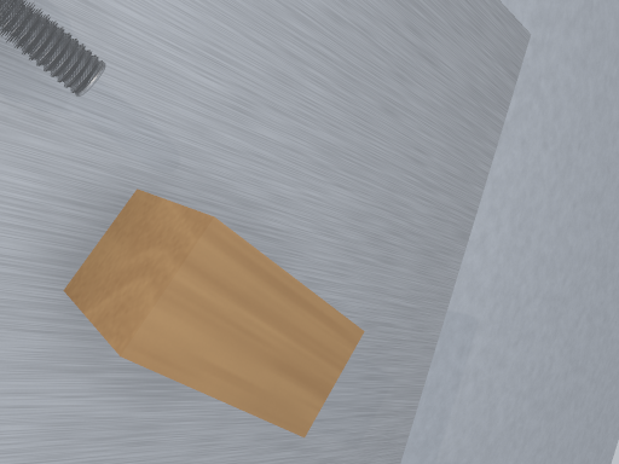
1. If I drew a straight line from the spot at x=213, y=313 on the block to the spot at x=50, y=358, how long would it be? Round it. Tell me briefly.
Approximately 3 in.
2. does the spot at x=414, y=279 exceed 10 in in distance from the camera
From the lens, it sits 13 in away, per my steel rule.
Yes.
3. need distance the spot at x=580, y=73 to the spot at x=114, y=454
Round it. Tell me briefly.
Straight line: 90 in.
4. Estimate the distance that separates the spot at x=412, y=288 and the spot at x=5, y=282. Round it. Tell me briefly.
Straight line: 9 in.
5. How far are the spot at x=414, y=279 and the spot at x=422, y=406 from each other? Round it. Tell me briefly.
62 in
